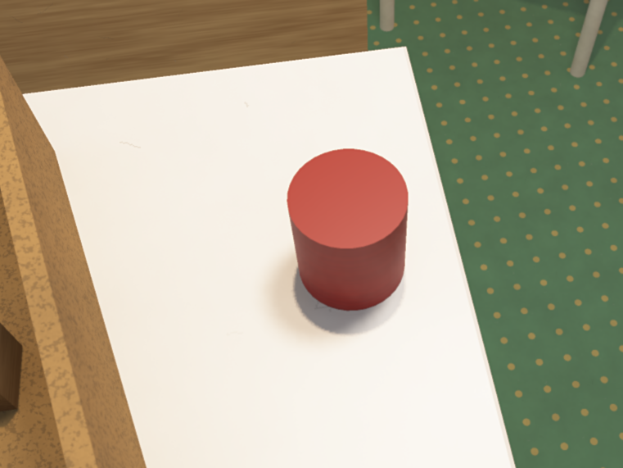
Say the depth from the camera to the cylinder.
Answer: 28.1 cm.
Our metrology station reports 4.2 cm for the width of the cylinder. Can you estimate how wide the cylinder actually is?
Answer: 4.2 cm.
